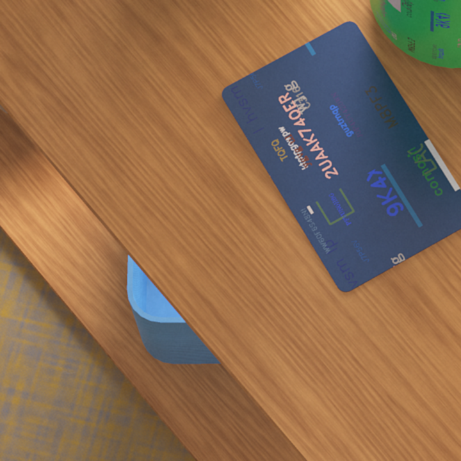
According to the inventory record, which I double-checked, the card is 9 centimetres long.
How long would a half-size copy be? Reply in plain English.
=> It works out to 4.5 centimetres.
